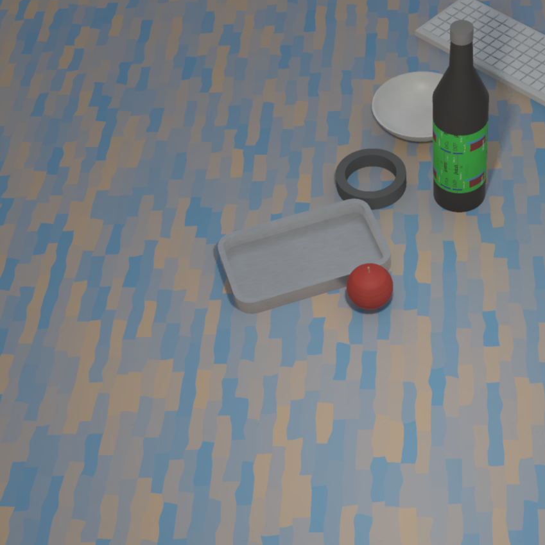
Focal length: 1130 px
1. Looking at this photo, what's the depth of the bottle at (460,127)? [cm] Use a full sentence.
The camera is separated from the bottle at (460,127) by 150 cm.
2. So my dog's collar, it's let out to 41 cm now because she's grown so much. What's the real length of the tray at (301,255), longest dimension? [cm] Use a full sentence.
Along its longest axis, the tray at (301,255) measures 22 cm.
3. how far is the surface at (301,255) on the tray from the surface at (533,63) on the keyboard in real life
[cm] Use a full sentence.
The 3D distance between the surface at (533,63) on the keyboard and the surface at (301,255) on the tray comes to 52 cm.
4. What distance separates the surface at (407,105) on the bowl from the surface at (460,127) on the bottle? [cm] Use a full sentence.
The segment joining the surface at (407,105) on the bowl and the surface at (460,127) on the bottle has a length of 29 cm.
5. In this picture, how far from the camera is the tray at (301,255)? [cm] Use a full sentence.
The camera is separated from the tray at (301,255) by 158 cm.
